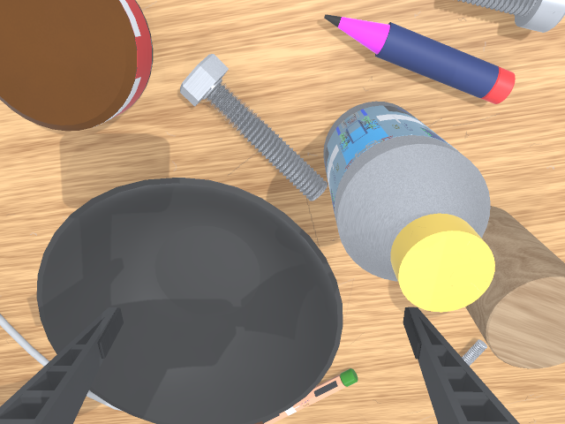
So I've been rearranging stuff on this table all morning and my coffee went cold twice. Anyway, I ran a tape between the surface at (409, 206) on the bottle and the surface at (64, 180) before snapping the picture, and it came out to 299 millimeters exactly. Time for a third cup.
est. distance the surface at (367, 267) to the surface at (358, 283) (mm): 171
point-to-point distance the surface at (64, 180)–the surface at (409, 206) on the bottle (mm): 299
